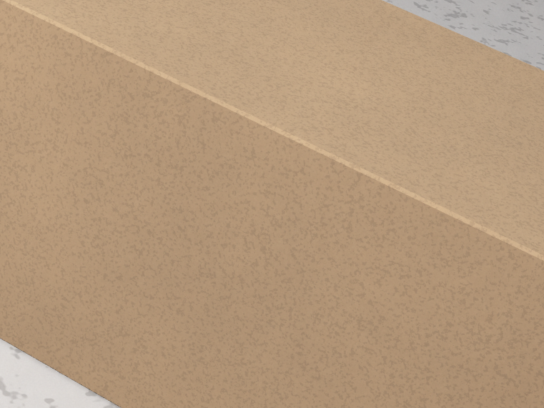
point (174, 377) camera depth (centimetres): 34.5
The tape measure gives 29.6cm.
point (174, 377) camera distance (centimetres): 29.6
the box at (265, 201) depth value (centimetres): 27.1
